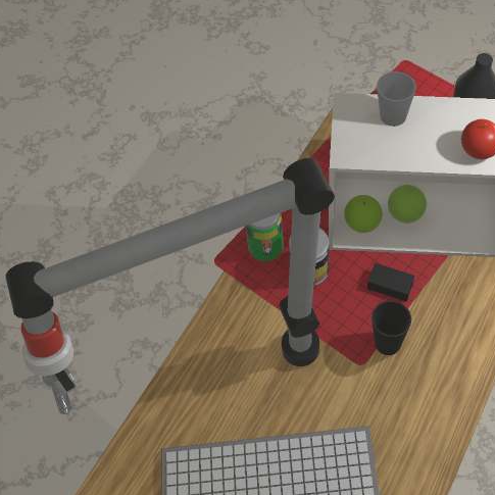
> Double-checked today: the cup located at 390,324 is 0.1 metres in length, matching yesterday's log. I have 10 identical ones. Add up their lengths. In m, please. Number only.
1
